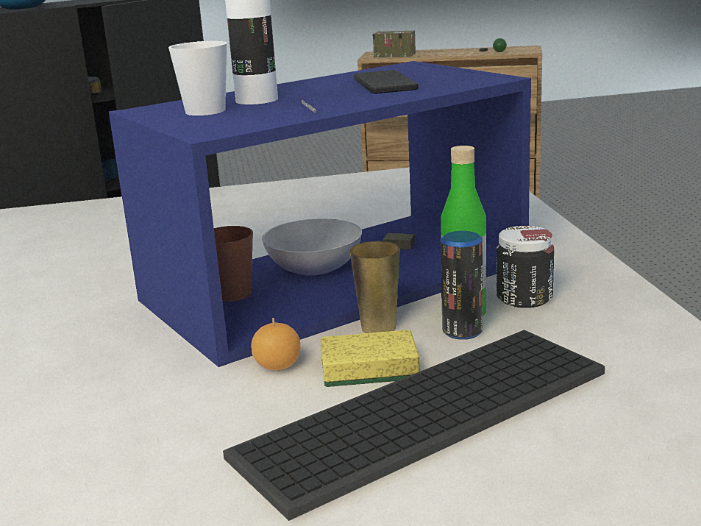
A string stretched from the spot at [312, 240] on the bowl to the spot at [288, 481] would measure 24.6 in.
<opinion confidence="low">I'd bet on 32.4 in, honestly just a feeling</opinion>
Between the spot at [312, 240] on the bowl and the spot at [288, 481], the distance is 24.6 in.
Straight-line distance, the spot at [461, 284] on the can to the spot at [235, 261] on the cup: 12.9 in.
